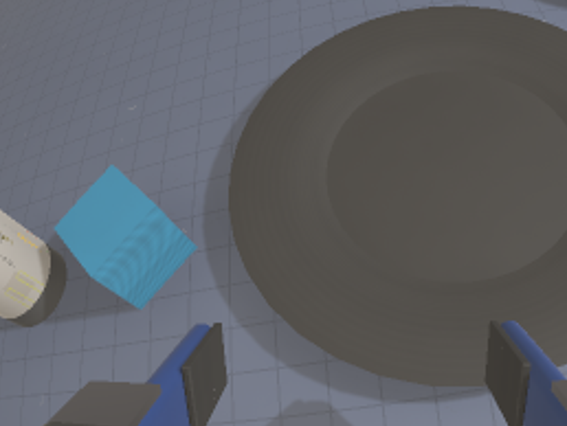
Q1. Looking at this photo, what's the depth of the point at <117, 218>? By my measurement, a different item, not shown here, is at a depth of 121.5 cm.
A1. 22.2 cm

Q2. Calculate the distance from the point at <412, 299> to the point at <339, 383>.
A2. 4.5 cm

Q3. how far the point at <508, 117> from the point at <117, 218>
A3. 18.9 cm

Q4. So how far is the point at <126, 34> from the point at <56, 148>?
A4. 11 cm

